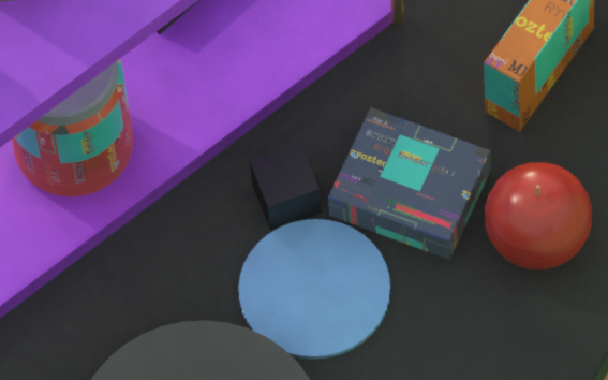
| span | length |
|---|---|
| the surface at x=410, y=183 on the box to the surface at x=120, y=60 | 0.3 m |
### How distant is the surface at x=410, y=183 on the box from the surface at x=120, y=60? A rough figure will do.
Straight line: 0.3 m.

